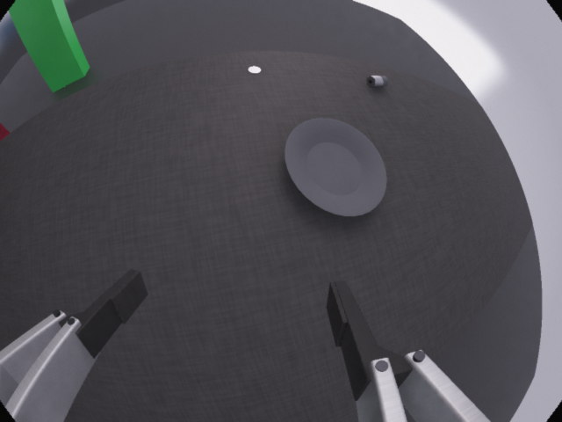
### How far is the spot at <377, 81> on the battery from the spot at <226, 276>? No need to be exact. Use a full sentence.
The direct distance between the spot at <377, 81> on the battery and the spot at <226, 276> works out to 0.45 m.

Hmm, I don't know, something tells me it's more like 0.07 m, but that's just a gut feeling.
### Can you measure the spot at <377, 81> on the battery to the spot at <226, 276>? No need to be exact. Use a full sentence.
In the real scene, the spot at <377, 81> on the battery and the spot at <226, 276> are separated by 0.45 m, point to point.

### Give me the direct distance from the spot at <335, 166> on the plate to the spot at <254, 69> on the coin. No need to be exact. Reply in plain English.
Straight-line distance, the spot at <335, 166> on the plate to the spot at <254, 69> on the coin: 0.23 m.

